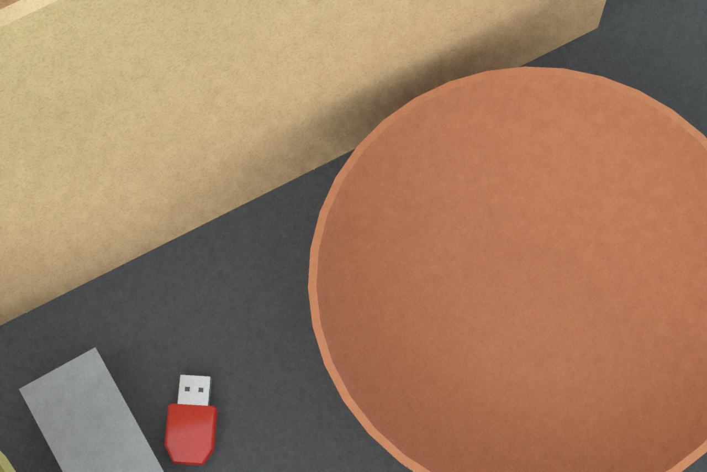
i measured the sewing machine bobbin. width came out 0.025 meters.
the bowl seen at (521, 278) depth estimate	0.665 meters
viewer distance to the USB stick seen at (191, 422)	0.643 meters
